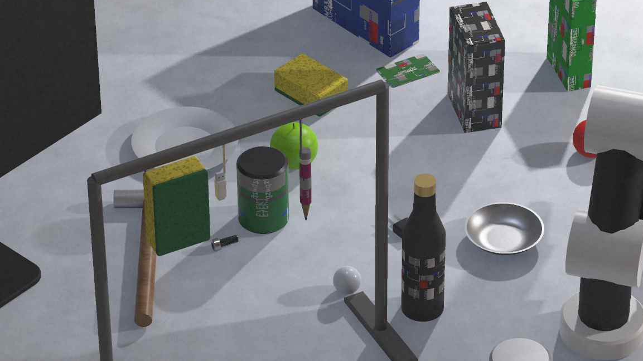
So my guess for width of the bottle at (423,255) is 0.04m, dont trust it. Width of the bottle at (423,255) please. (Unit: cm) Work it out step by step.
Distance from the camera: about 406.4 cm
Edge pixels: (402, 247), (445, 248)
Size in pixels = sqrt((445 - 402)^2 + (248 - 247)^2) = 43 px
Focal length: about 2950 px
Actual size = distance from the camera * size in pixels / focal length = 406.4 * 43 / 2950 = 5.9 cm
